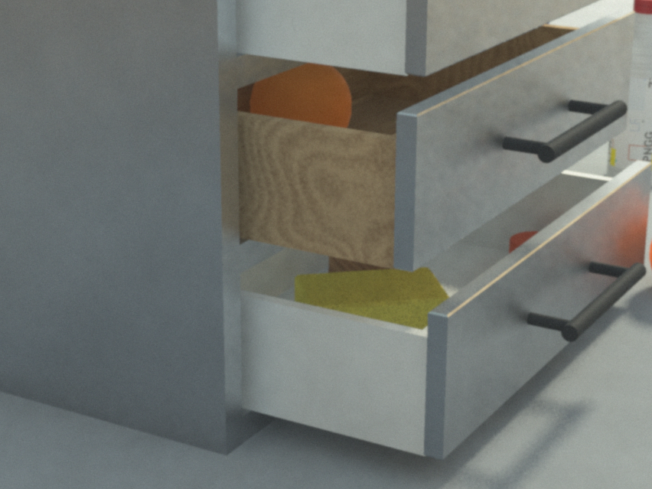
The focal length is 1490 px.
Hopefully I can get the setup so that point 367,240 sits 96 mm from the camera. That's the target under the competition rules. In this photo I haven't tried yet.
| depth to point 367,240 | 813 mm |
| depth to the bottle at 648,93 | 1346 mm |
